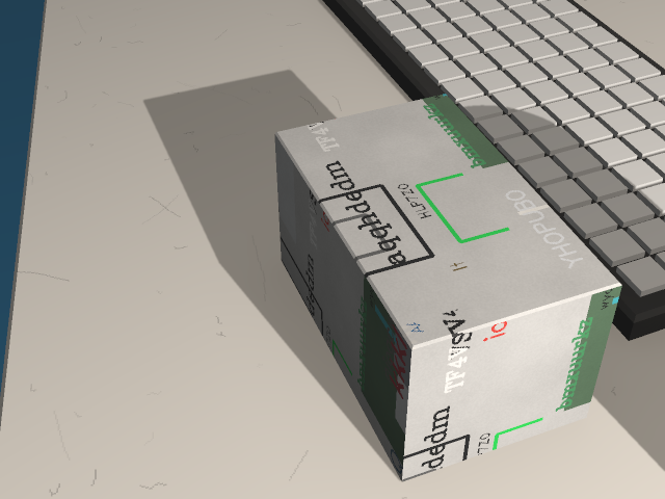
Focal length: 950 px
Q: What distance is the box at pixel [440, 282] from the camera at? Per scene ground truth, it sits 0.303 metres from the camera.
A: 0.303 metres
